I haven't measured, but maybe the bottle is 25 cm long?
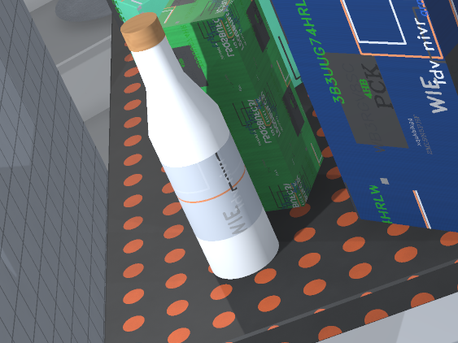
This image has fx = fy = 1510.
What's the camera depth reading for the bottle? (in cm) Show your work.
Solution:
True span ≈ 23.6 cm
Opposite edges: (134, 16), (254, 272)
Apparent span = √((254 − 134)² + (272 − 16)²) = 283 px
Depth = focal length × true span ÷ apparent span = 1510 × 23.6 ÷ 283 = 125.9 cm
